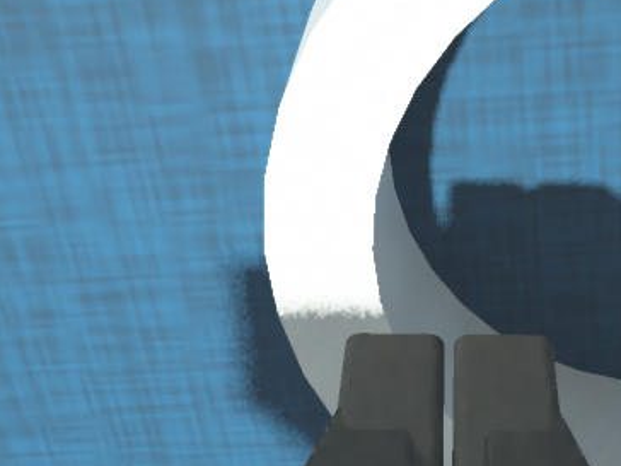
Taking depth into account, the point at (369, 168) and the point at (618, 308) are 0.052 m apart.
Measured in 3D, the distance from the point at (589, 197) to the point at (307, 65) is 0.049 m.
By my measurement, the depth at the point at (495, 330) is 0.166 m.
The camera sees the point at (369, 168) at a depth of 0.125 m.
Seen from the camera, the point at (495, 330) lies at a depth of 0.166 m.
